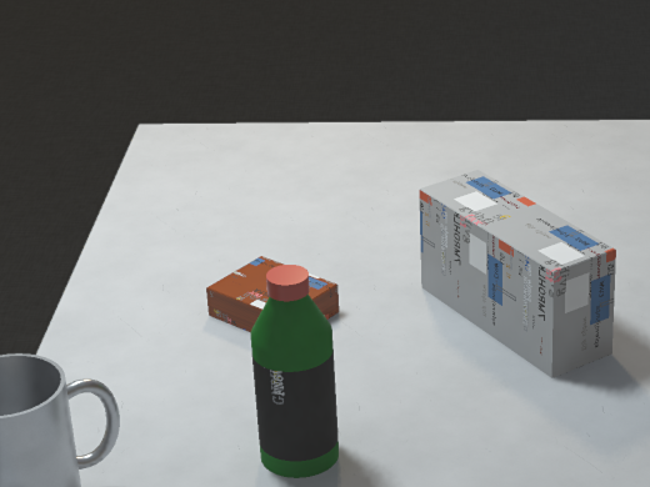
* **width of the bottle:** 57mm
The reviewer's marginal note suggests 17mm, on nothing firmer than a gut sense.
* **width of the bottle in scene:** 57mm
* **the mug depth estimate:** 1170mm
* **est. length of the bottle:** 162mm
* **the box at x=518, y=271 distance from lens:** 1354mm
